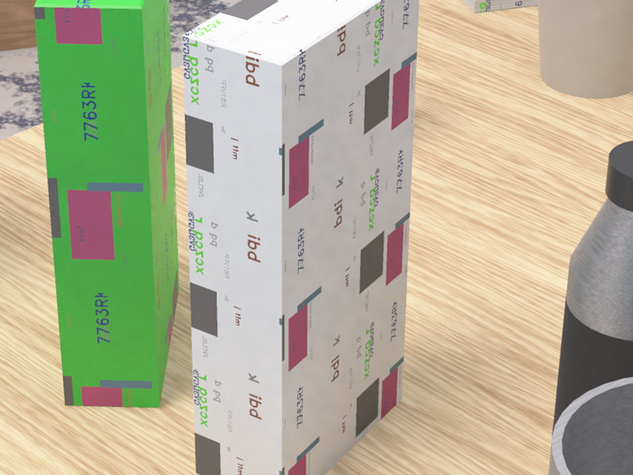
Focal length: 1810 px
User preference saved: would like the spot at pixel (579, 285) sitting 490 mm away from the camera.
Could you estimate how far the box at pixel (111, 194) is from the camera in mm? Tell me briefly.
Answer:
680 mm, roughly.
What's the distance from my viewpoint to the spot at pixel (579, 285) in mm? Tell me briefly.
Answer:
Depth: 631 mm.
